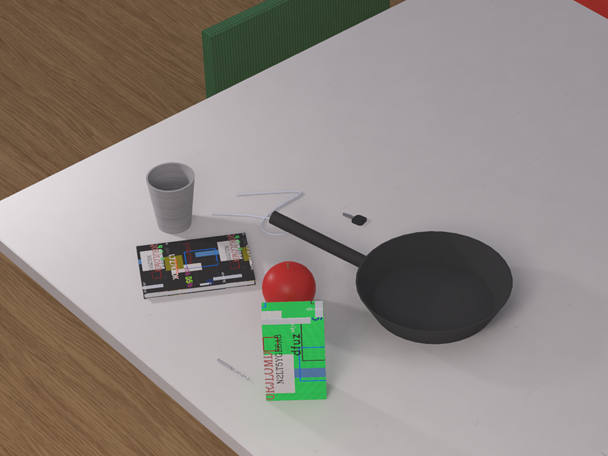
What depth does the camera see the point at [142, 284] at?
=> Around 3.21 metres
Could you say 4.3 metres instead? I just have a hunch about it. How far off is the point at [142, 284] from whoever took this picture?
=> Around 3.21 metres
